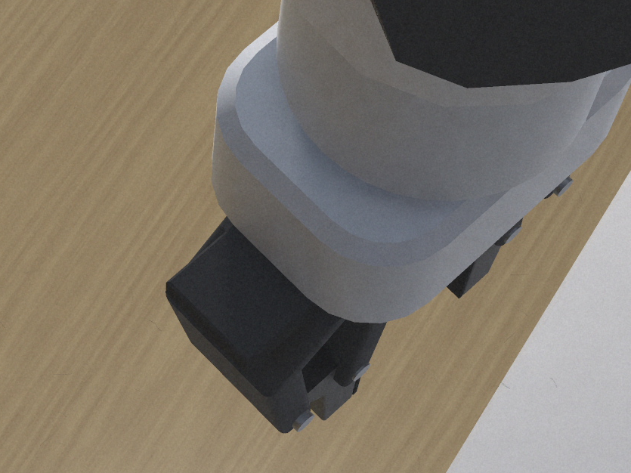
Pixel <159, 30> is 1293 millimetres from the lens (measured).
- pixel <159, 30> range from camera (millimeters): 1293
